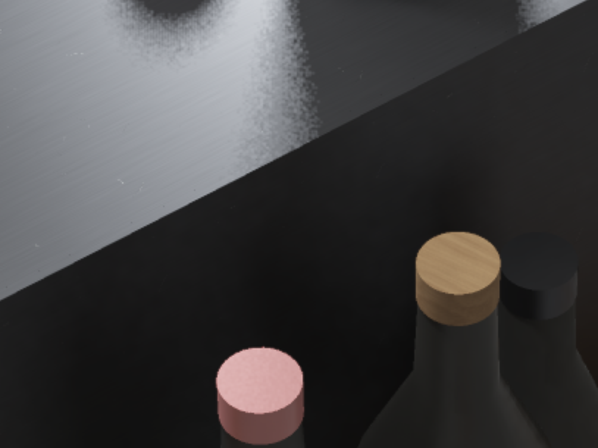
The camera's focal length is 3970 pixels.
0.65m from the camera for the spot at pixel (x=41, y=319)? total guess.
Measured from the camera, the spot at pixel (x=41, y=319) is 1.41m away.
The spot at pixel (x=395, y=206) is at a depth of 1.49m.
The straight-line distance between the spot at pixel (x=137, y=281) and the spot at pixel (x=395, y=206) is 0.12m.
